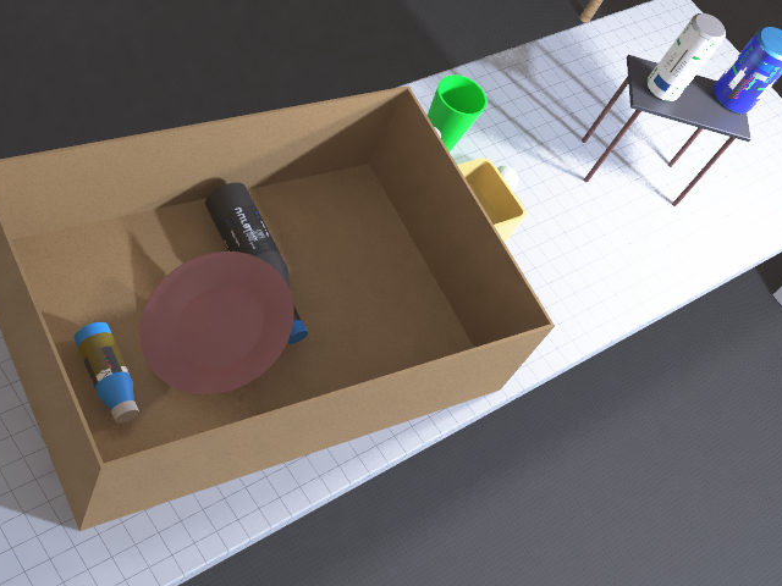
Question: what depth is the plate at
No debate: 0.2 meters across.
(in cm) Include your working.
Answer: Actual size ≈ 20.0 cm, as given
Edge pixels: (161, 378), (272, 267)
Size in the image = √((272 − 161)² + (378 − 267)²) = 157 px
Focal length ≈ 1220 px
Depth = focal length × actual size ÷ size in the image = 1220 × 20.0 ÷ 157 = 155.4 cm
